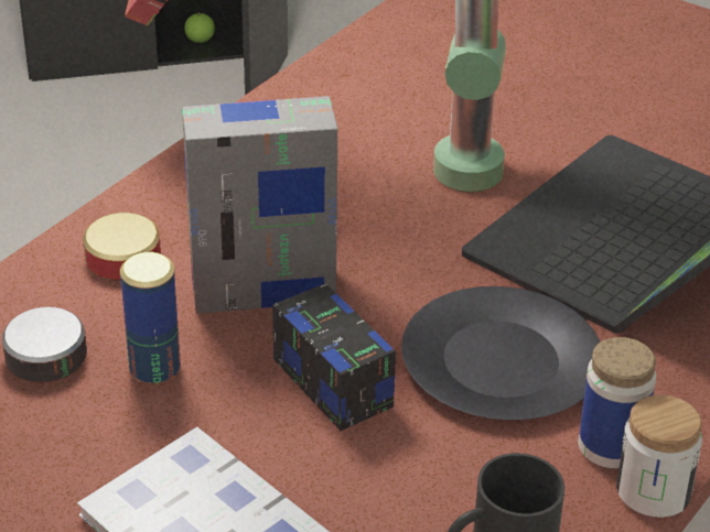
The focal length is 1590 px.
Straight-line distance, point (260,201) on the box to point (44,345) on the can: 0.26 m.
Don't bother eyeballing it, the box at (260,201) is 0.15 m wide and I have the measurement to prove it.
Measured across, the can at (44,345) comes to 0.08 m.
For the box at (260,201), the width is 0.15 m.
